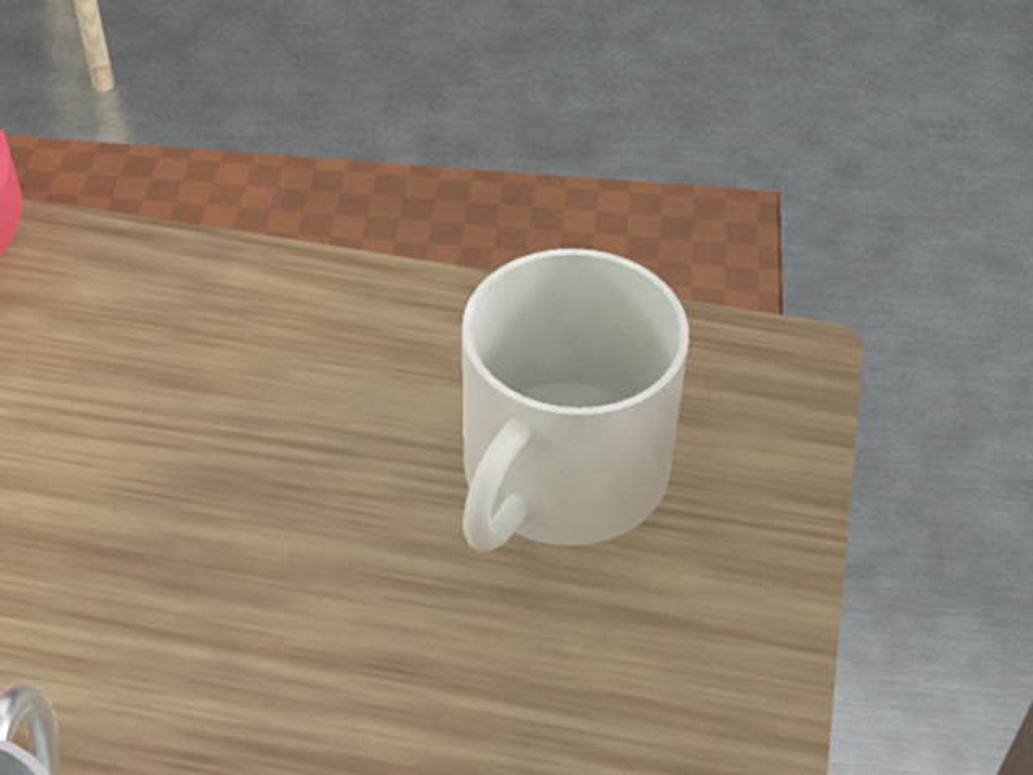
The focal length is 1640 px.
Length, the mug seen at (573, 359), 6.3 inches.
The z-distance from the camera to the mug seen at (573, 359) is 37.4 inches.
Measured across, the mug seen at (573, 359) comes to 4.4 inches.
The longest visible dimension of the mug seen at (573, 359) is 6.3 inches.
